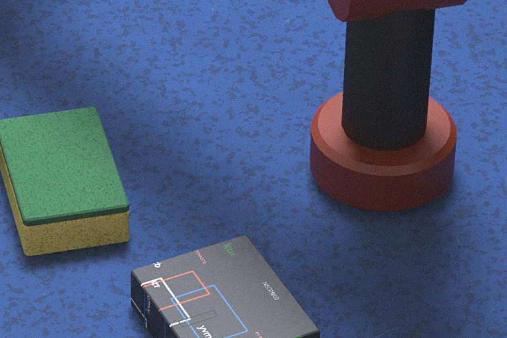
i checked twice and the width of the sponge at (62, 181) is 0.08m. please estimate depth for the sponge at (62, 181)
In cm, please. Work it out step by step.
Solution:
Real size = 8.0 cm, as given
Edges: (6, 189), (118, 172)
Size in pixels = sqrt((118 - 6)^2 + (189 - 172)^2) = 113 px
Focal length ≈ 2750 px
Distance = focal length * real size / size in pixels = 2750 * 8.0 / 113 = 194.7 cm
